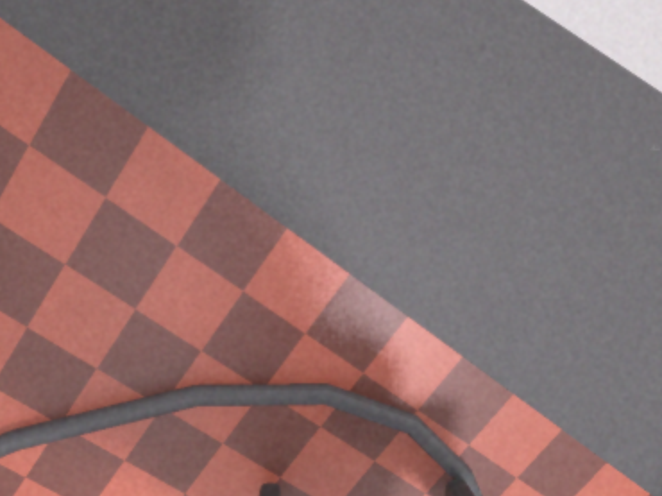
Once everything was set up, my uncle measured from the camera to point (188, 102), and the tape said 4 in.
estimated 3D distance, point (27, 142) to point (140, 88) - 1 in
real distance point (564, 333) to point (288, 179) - 3 in
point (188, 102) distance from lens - 4 in
